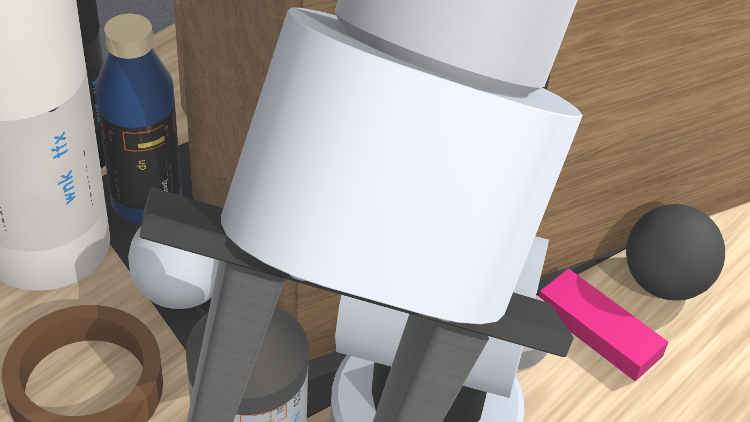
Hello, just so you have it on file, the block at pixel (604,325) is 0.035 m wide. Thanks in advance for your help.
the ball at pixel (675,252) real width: 0.065 m
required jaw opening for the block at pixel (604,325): 0.035 m
